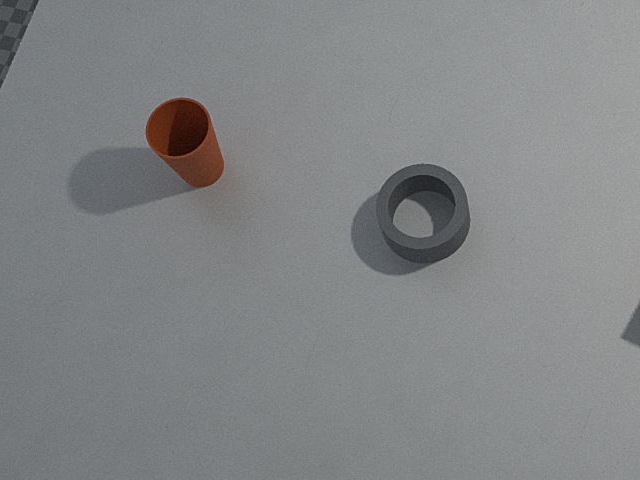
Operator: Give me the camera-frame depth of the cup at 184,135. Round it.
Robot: 1.6 meters
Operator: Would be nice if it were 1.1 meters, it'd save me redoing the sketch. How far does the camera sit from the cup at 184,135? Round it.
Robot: 1.6 meters
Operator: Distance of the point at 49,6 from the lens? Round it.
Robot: 1.7 meters
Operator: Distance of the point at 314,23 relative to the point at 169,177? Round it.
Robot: 0.3 meters
